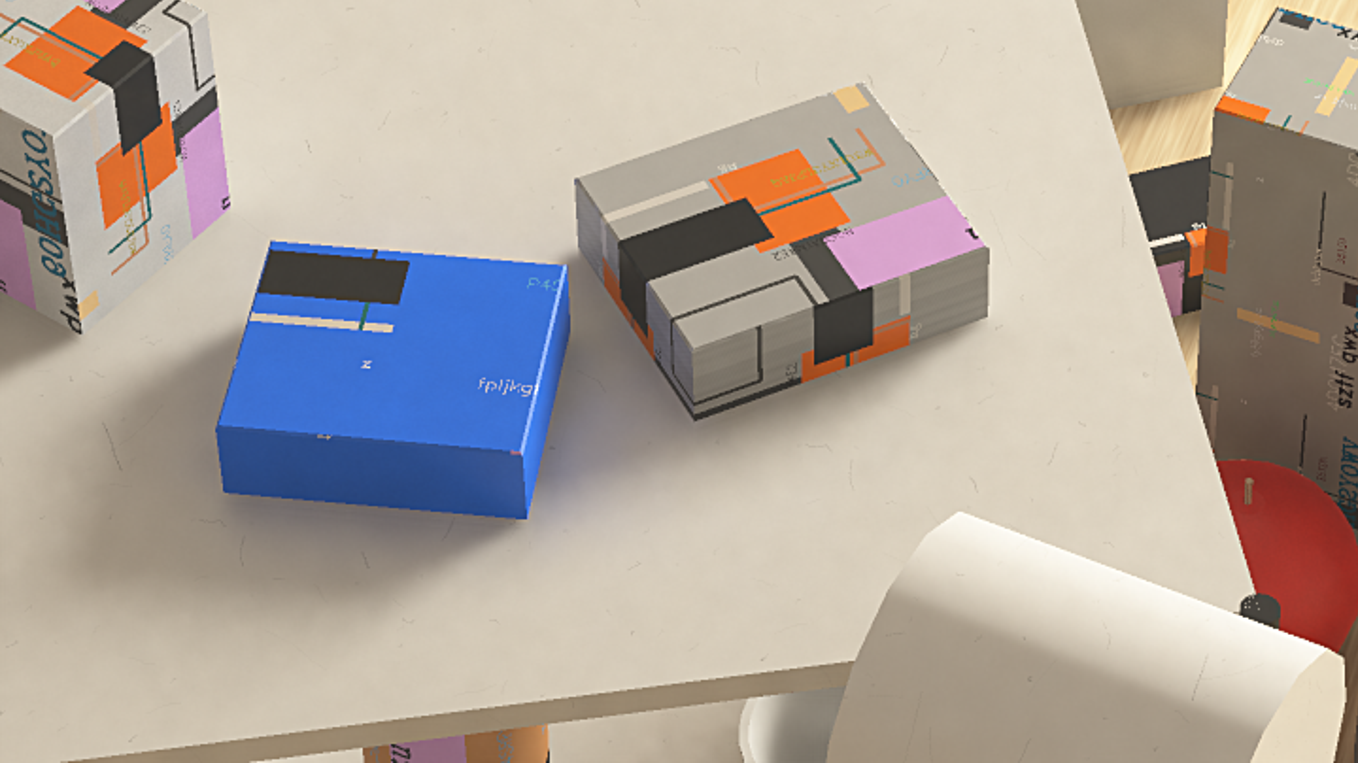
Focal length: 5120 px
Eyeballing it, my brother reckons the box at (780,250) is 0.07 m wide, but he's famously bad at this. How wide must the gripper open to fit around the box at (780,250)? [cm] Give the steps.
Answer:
Depth: about 140.5 cm
Edges: (618, 306), (945, 189)
Apparent span = sqrt((945 - 618)^2 + (306 - 189)^2) = 347 px
Physical span = depth * apparent span / focal length = 140.5 * 347 / 5120 = 9.5 cm
